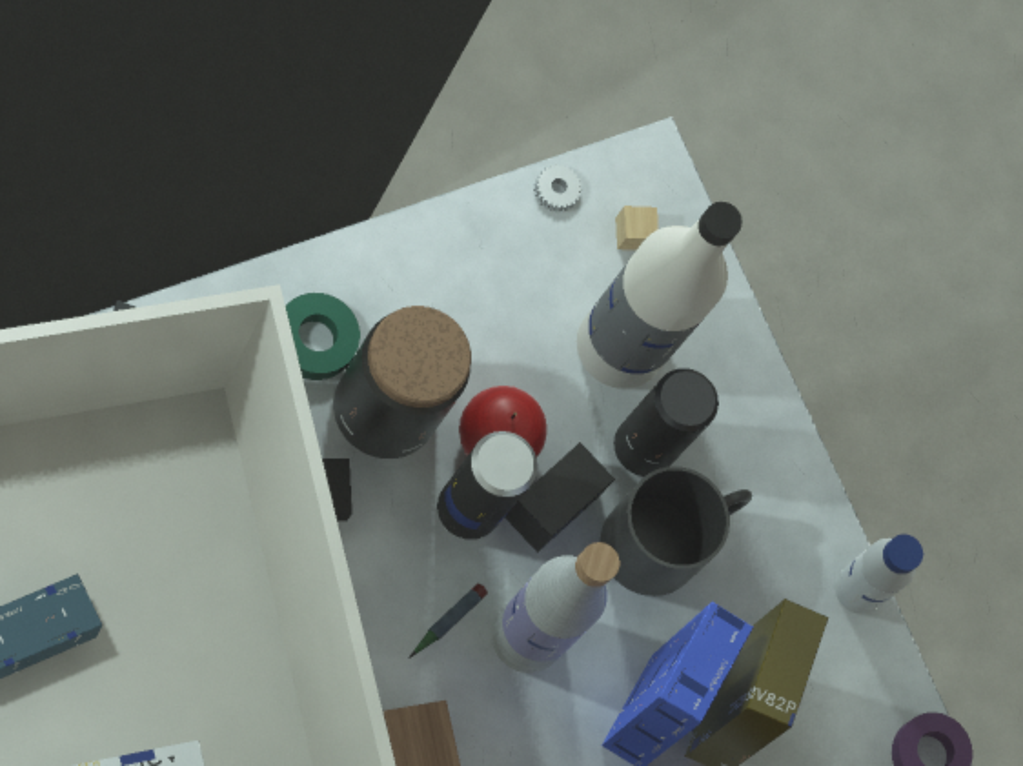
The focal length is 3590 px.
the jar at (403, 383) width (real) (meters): 0.09
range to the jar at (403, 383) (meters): 2.78
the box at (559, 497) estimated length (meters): 0.09
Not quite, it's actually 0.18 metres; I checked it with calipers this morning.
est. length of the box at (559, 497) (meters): 0.18
